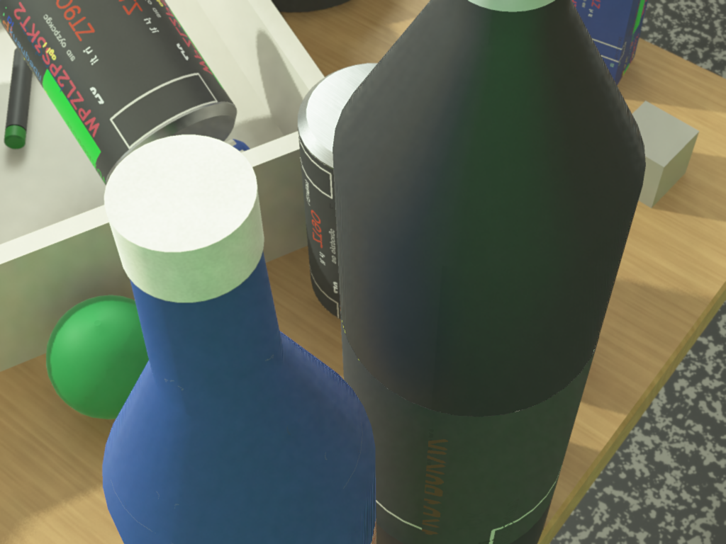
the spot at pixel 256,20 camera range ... 23.4 in.
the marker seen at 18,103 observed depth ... 25.1 in.
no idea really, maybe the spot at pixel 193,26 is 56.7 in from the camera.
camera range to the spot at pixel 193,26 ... 27.1 in.
